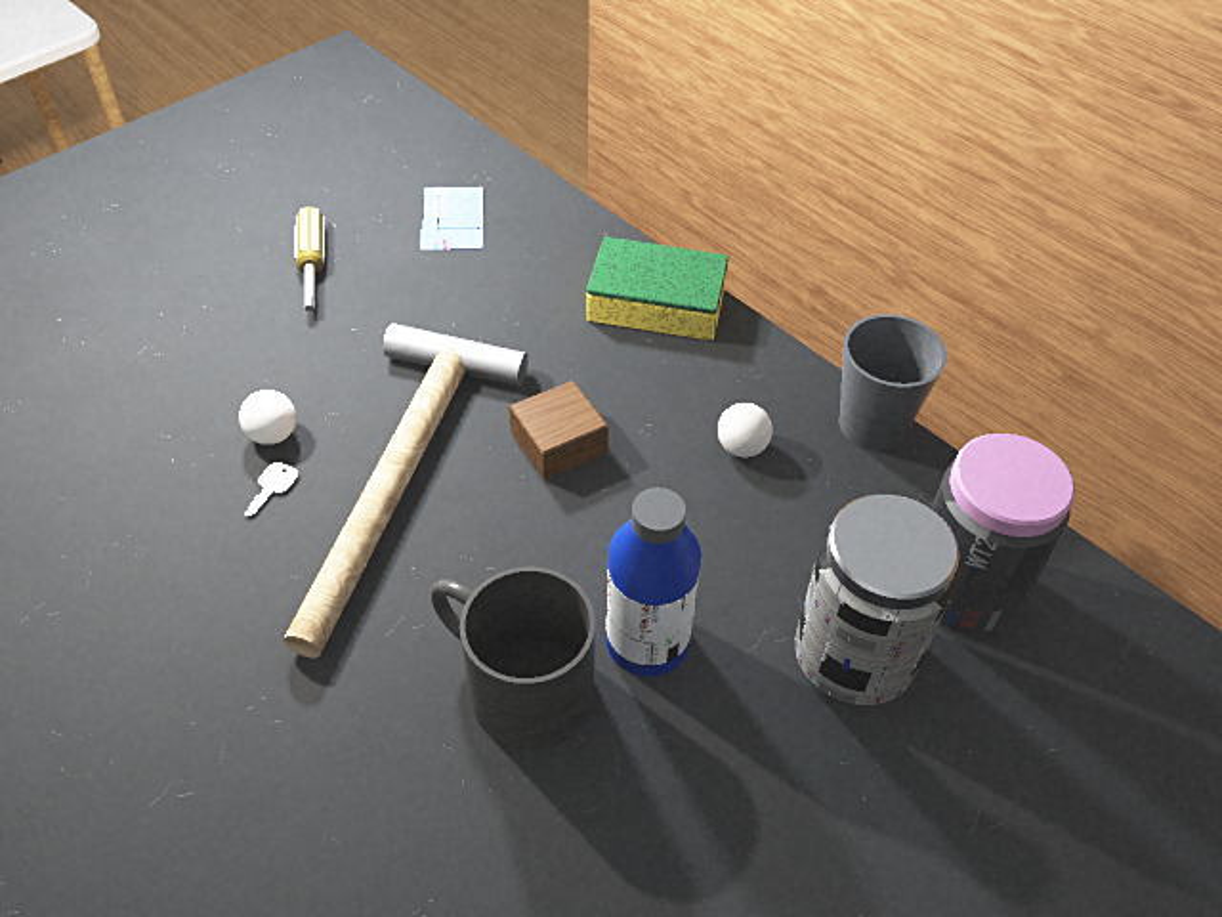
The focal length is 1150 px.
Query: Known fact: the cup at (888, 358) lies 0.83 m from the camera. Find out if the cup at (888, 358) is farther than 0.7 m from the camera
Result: yes
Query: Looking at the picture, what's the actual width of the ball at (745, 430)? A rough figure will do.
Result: 0.04 m wide.
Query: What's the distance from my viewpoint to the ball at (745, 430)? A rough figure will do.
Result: Depth: 0.8 m.
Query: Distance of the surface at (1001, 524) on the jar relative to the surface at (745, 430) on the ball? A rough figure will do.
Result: I get 0.2 m.
